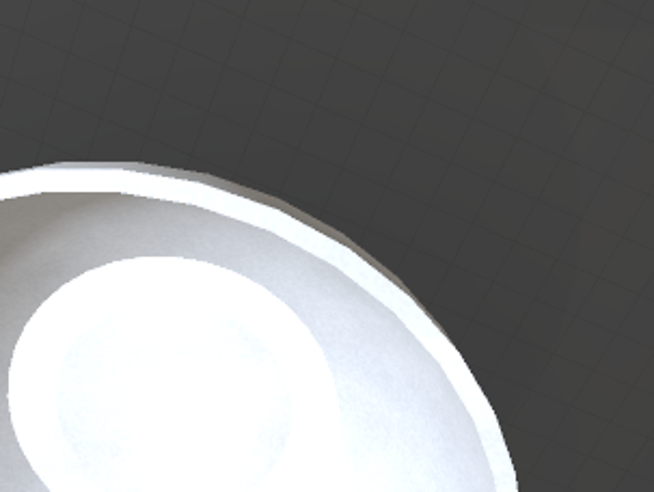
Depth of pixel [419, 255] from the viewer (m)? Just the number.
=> 0.172
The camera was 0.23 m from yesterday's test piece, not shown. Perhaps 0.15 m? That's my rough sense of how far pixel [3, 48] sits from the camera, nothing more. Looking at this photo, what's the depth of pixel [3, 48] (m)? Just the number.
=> 0.162
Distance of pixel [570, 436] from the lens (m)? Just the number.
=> 0.184
